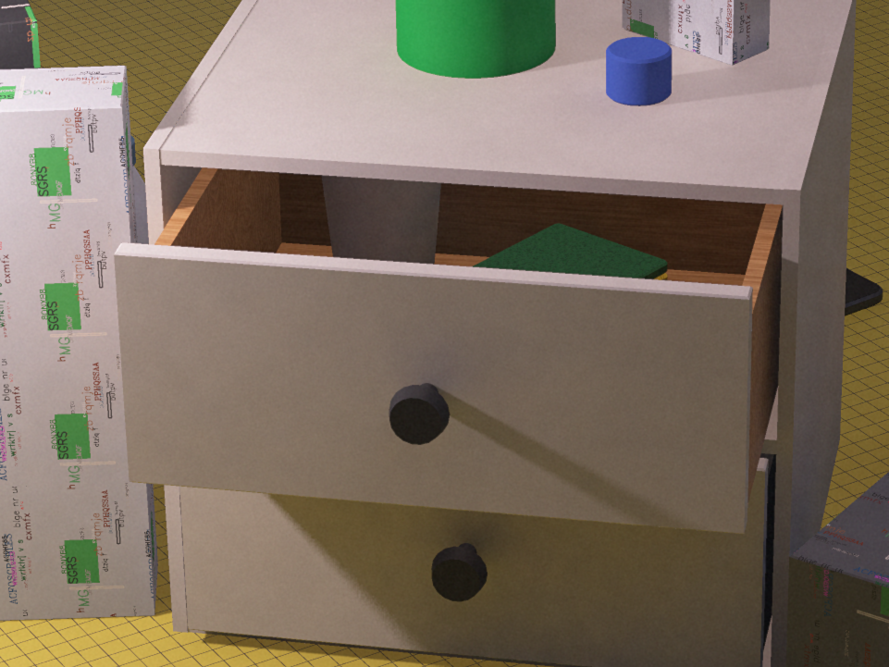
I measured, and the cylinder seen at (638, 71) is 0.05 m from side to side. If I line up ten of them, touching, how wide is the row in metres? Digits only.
0.5
